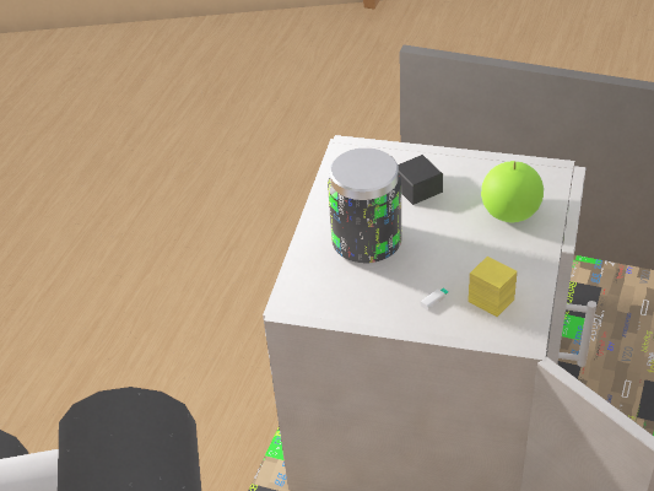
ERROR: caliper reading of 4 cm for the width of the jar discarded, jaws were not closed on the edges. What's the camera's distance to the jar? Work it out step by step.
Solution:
Real size ≈ 7.7 cm
Opposite edges: (329, 206), (400, 204)
Apparent size = √((400 − 329)² + (206 − 204)²) = 71 px
Focal length ≈ 1100 px
Distance = focal length × real size / apparent size = 1100 × 7.7 / 71 = 119.3 cm
